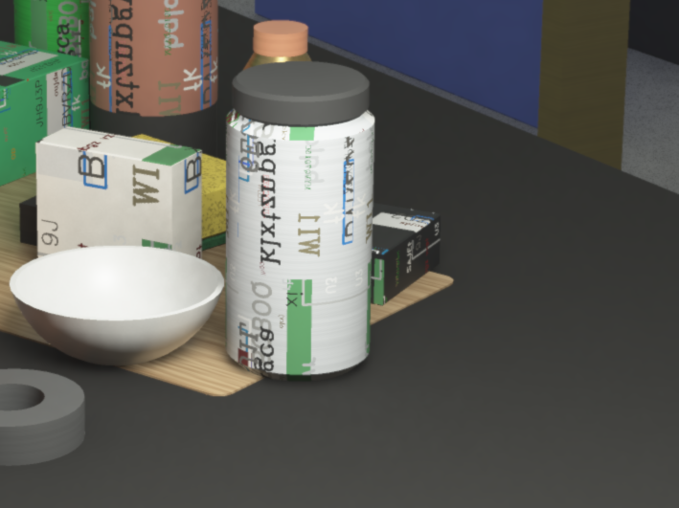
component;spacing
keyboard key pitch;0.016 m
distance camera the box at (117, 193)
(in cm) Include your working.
Physical span ≈ 5.7 cm
Opposite edges: (118, 245), (119, 136)
Apparent span = √((119 − 118)² + (245 − 136)²) = 109 px
Focal length ≈ 2730 px
Depth = focal length × physical span / apparent span = 2730 × 5.7 / 109 = 142.8 cm
